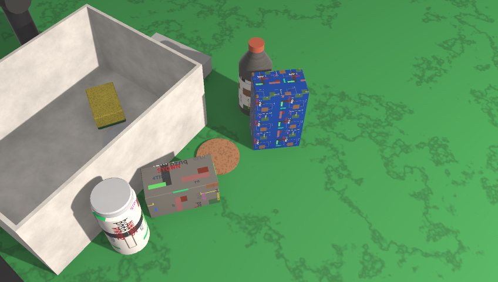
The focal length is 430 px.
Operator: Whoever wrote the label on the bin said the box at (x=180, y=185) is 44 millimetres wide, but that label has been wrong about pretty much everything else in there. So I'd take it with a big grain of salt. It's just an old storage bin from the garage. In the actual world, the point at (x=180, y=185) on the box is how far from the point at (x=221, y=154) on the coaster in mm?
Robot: 146 millimetres.
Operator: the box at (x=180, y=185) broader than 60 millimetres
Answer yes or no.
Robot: Yes.
